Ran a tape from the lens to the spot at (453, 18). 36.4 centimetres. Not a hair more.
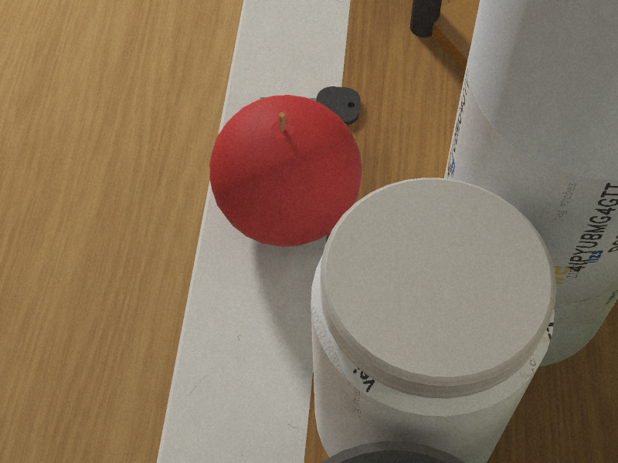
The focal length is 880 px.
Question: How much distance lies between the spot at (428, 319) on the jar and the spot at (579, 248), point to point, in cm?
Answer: 5.3 centimetres

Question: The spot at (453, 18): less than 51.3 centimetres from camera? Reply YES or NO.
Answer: YES

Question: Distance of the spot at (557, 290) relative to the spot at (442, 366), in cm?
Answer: 6.9 centimetres

